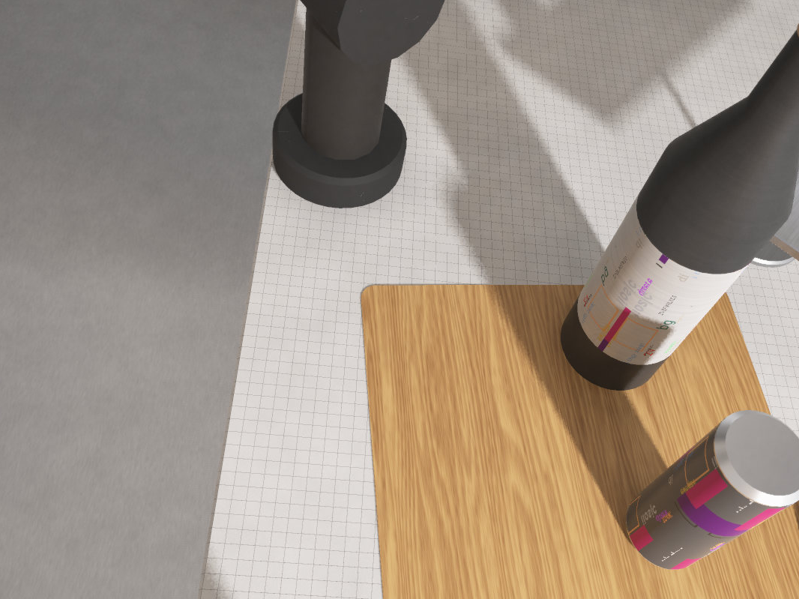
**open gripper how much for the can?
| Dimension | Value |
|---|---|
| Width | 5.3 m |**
It looks closer to 5.3 centimeters, so I'd double-check that 5.3 m.

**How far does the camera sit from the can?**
41.7 centimeters

